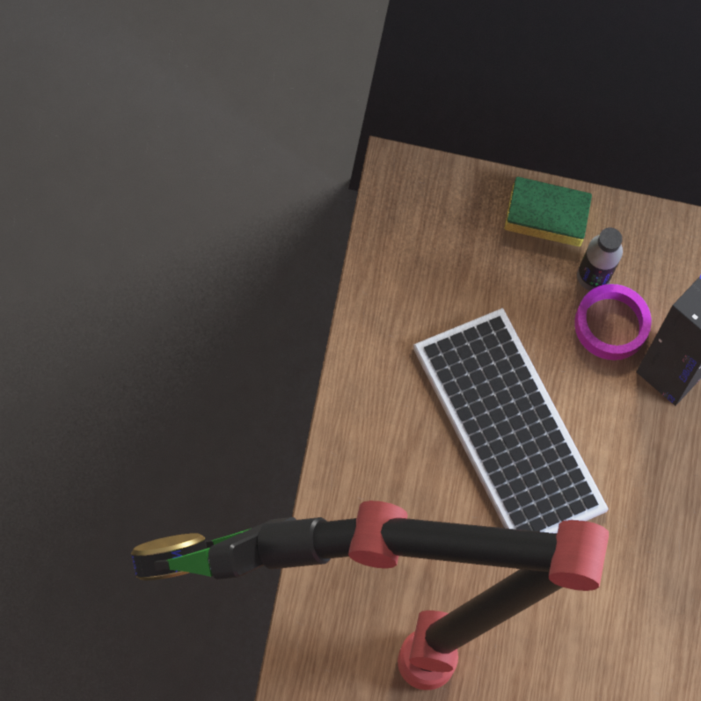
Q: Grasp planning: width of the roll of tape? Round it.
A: 0.1 m
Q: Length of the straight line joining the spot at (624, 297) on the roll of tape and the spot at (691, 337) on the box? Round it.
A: 0.2 m
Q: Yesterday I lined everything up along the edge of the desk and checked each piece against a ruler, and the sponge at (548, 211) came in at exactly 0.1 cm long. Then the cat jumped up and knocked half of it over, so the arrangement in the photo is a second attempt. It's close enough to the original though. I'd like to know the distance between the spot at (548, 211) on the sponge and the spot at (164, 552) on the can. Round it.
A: 0.8 m
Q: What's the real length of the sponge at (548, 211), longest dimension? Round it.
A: I think there's been a mix-up: it looks like 0.1 m, not 0.1 cm.
